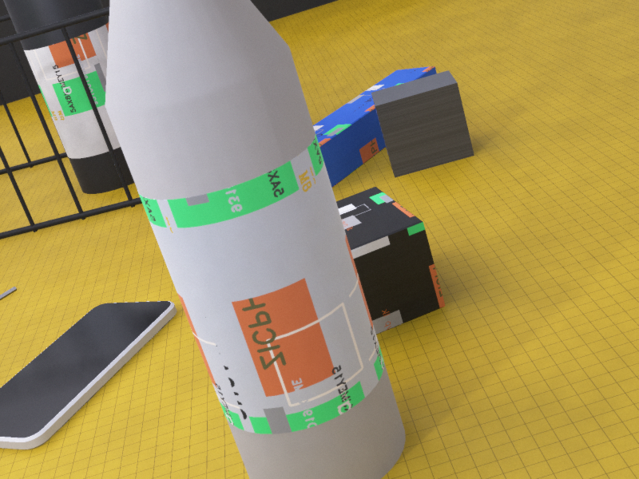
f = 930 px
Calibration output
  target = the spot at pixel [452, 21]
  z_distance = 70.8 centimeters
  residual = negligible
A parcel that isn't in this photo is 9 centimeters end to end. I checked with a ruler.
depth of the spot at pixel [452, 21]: 70.8 centimeters.
